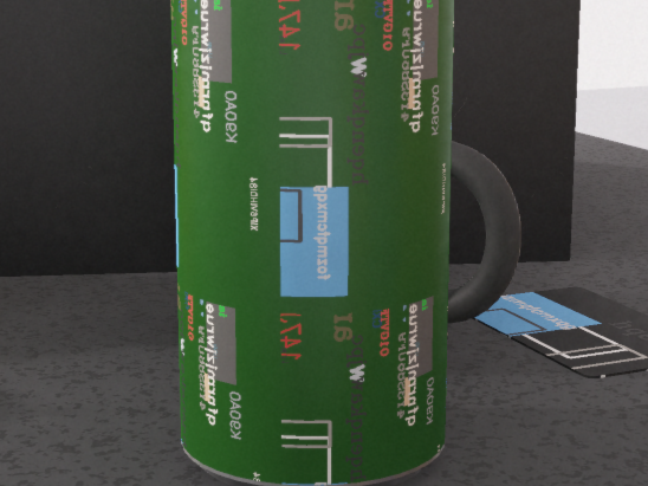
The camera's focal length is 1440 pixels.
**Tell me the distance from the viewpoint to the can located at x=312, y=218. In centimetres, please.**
31.4 cm

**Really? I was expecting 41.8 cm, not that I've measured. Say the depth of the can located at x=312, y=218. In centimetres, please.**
31.4 cm

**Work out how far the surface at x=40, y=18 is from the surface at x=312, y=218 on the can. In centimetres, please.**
23.1 cm

